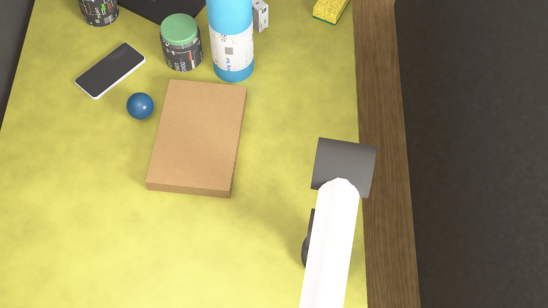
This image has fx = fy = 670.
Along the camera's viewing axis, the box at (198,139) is 133.1 cm out.
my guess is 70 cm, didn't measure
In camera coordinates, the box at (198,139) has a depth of 133.1 cm.
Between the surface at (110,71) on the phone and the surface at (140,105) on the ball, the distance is 15.1 cm.
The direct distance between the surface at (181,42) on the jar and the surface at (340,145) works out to 65.2 cm.
